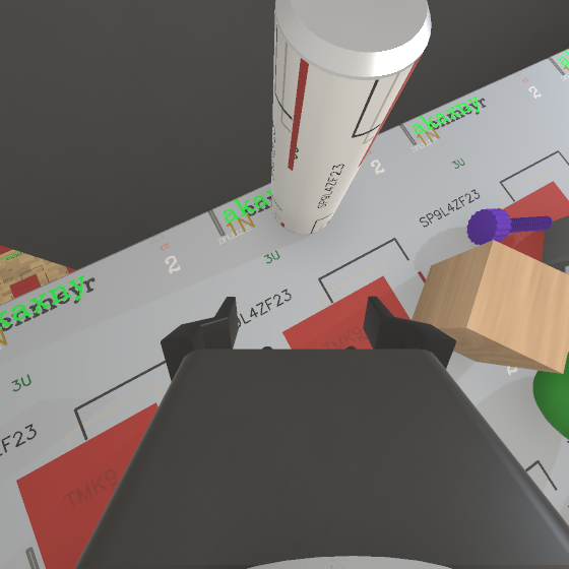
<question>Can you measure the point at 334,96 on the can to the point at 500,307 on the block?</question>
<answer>roughly 14.4 cm</answer>
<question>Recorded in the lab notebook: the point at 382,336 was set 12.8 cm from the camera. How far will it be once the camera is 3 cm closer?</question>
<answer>9.8 cm</answer>
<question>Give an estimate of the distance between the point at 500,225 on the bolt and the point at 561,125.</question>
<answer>roughly 17 cm</answer>
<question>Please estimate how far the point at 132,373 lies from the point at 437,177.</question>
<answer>roughly 30.1 cm</answer>
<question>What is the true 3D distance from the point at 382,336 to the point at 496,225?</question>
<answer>roughly 14.6 cm</answer>
